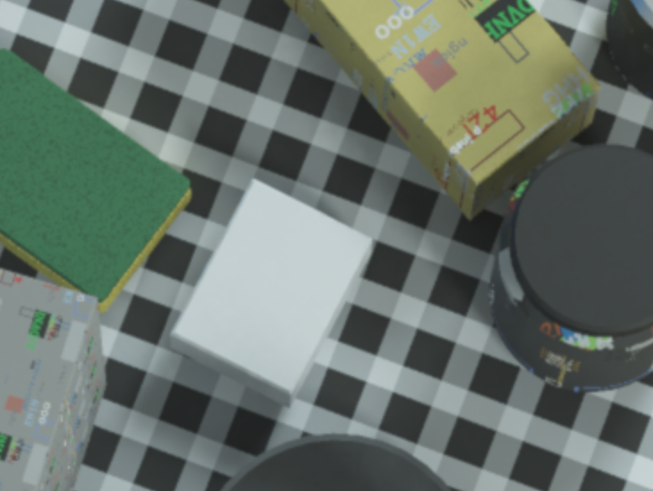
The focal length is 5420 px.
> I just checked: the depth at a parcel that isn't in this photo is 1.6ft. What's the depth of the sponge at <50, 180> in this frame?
Approximately 7.7ft.
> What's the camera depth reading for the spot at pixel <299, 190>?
The spot at pixel <299, 190> sits about 7.8ft away.
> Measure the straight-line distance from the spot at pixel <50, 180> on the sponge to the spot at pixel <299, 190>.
The distance is about 0.4ft.
